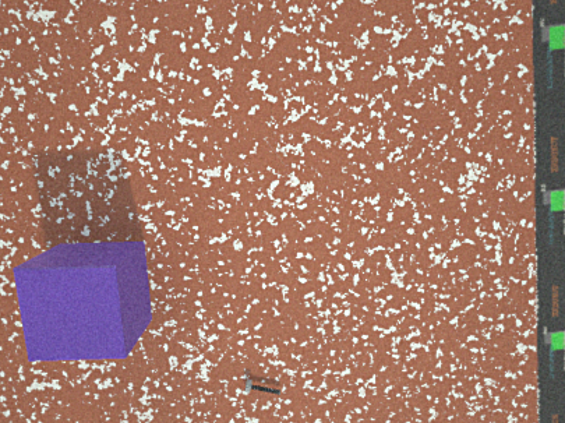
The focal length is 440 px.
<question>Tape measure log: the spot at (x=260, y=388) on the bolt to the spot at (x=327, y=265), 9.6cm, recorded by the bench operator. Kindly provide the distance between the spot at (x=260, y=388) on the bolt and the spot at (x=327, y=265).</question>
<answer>9.6cm.</answer>
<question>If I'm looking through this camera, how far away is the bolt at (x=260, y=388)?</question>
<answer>About 29.2cm.</answer>
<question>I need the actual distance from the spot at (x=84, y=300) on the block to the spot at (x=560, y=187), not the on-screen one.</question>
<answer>About 131.8cm.</answer>
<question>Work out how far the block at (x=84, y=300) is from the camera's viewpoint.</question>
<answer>About 22.9cm.</answer>
